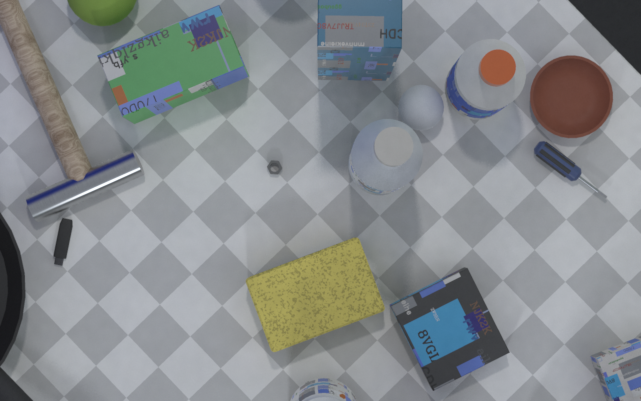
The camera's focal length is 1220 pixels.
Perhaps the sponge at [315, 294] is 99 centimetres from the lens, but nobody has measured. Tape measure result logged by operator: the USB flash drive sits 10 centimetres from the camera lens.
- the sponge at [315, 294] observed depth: 112 centimetres
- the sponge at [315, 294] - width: 7 centimetres
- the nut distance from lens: 116 centimetres
